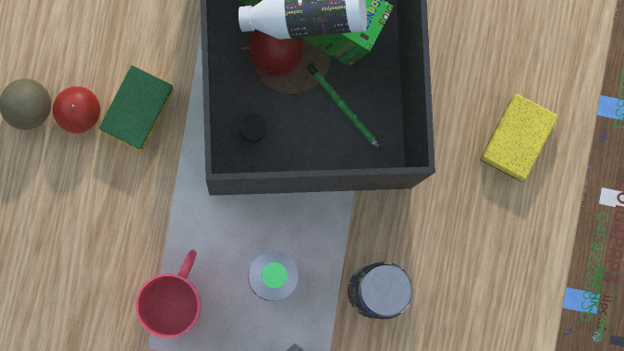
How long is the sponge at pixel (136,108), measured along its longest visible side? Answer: 0.3 feet
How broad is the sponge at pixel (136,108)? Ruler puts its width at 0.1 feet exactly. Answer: 0.1 feet
